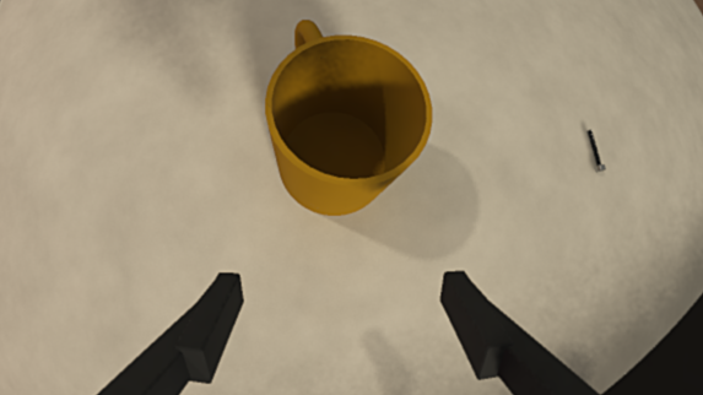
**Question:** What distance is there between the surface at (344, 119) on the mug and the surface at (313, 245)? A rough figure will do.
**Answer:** 4 inches.

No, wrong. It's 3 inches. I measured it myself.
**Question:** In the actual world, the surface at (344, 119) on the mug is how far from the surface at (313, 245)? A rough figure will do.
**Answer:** 3 inches.

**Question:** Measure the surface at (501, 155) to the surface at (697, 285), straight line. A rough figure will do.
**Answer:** 12 inches.

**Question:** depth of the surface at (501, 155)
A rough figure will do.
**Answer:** 8 inches.

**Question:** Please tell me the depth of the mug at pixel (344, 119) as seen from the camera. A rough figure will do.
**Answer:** 8 inches.

